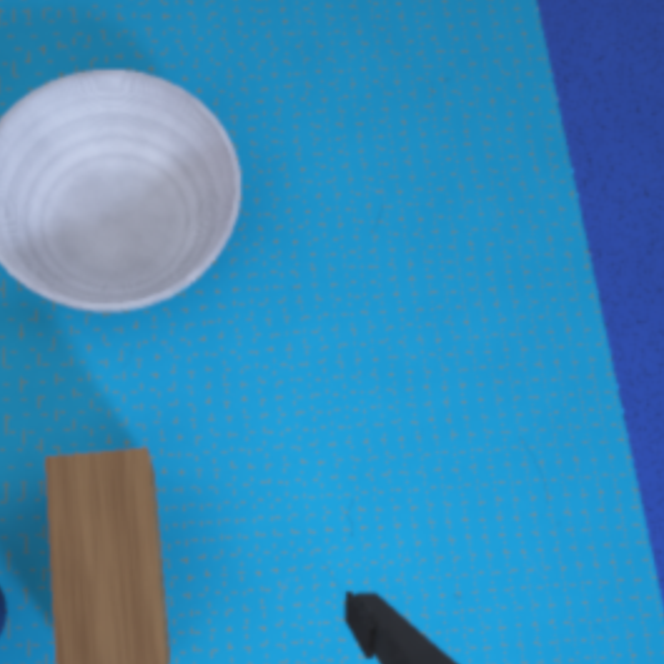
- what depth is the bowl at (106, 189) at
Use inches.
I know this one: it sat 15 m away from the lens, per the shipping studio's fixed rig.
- About 14.6 inches, going by the photo. Is 15 m a typo?
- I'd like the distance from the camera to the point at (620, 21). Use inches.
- 54.1 inches
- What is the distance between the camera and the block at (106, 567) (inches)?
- 9.5 inches
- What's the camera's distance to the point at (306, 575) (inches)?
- 12.4 inches
